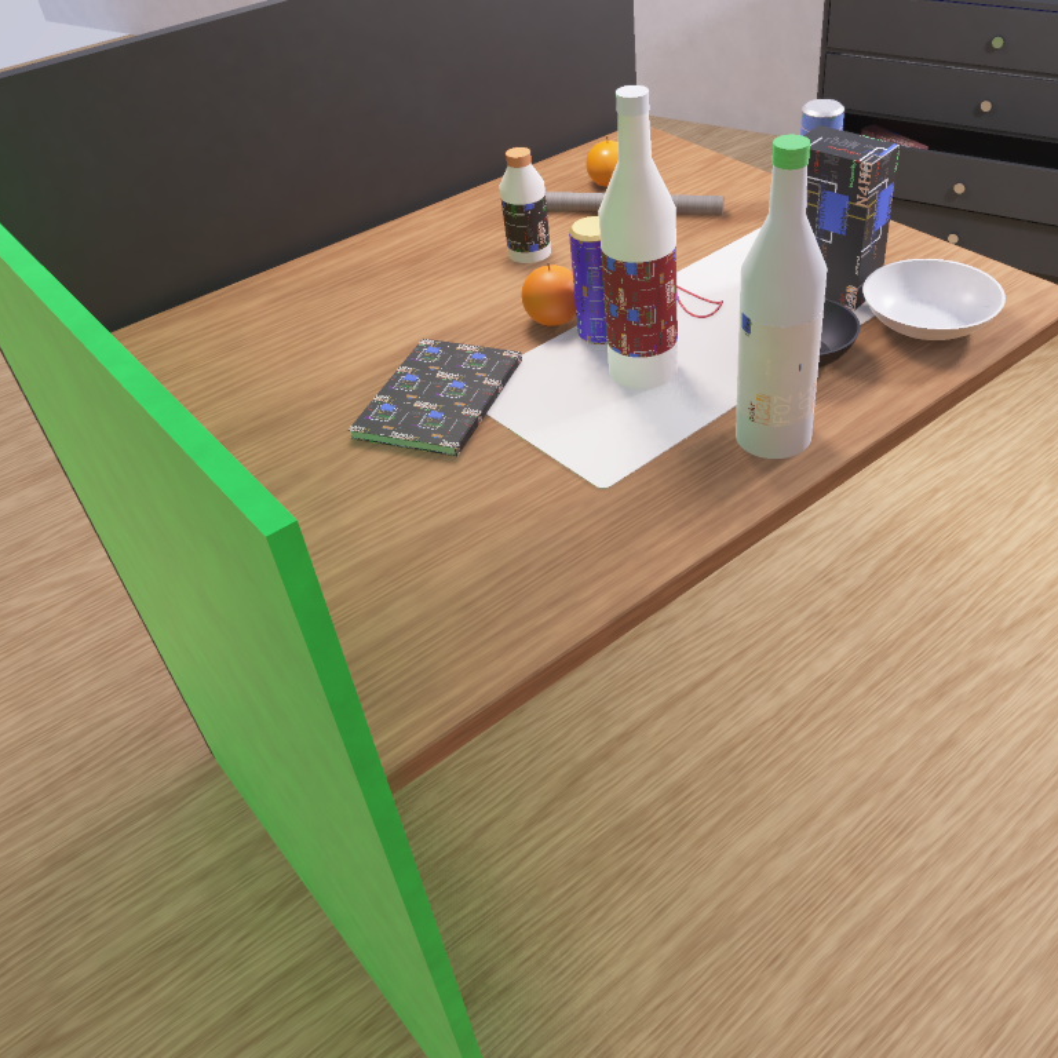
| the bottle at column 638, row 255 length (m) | 0.303 |
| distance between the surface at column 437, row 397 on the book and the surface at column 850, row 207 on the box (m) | 0.495 |
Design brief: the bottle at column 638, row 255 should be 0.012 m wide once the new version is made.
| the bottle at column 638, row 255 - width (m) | 0.073 |
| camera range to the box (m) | 1.152 |
